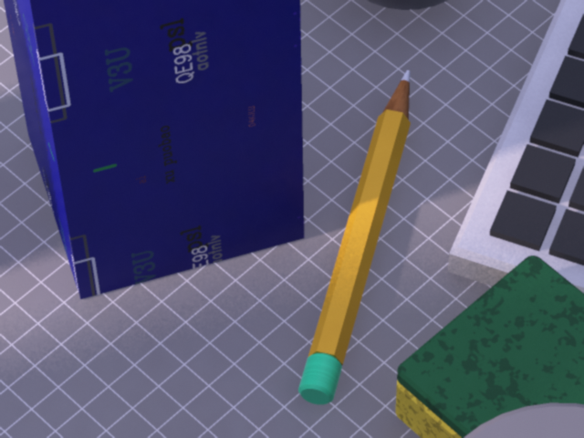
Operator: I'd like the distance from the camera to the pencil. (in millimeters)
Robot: The depth is 684 mm.
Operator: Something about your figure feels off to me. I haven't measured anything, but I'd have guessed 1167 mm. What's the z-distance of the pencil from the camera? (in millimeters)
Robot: It's about 684 mm away.
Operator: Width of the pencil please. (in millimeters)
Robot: roughly 11 mm
